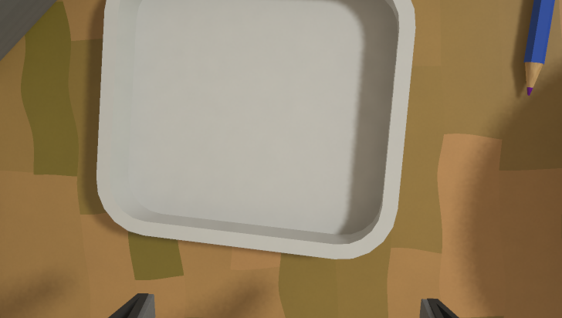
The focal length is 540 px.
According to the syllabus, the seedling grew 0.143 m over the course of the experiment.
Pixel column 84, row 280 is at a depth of 0.261 m.
